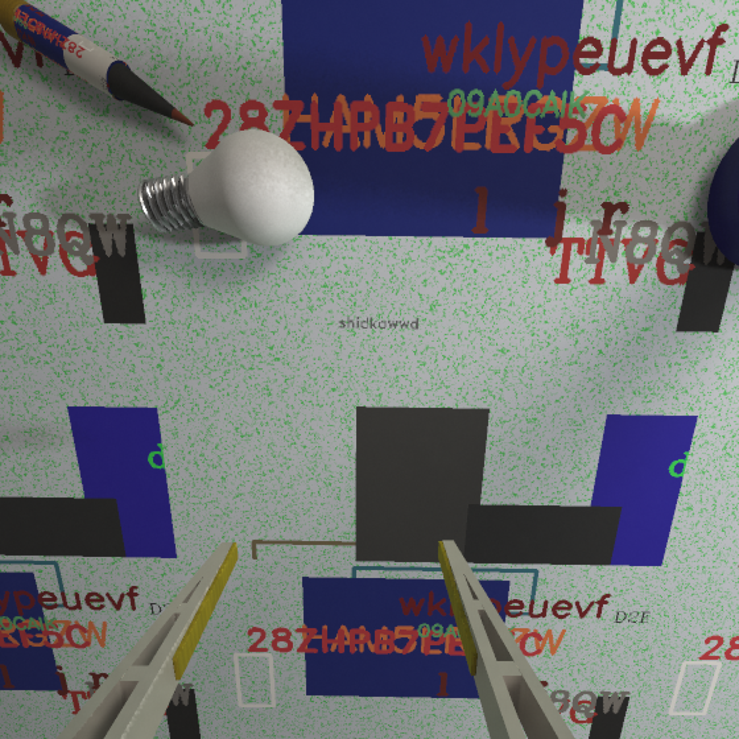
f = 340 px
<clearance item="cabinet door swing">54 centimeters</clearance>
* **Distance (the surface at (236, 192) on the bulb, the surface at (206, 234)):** 6.5 centimeters
